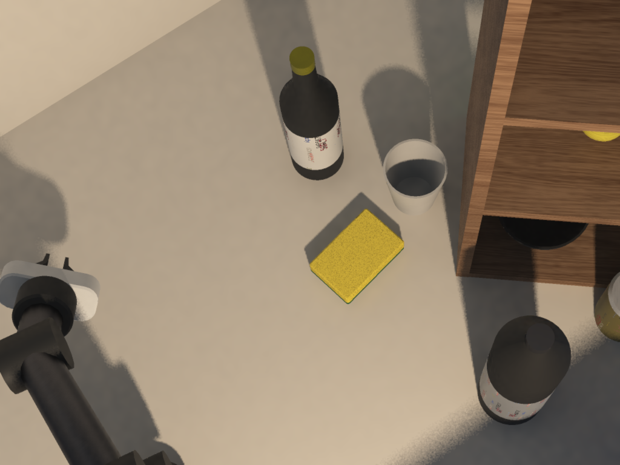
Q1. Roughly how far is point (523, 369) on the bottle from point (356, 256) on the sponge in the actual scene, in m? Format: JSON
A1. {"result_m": 0.37}

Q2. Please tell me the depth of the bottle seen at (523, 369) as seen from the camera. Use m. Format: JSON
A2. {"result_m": 1.22}

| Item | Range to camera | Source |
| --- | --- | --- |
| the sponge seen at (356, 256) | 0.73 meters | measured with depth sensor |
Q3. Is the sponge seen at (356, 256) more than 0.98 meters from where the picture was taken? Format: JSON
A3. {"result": false}

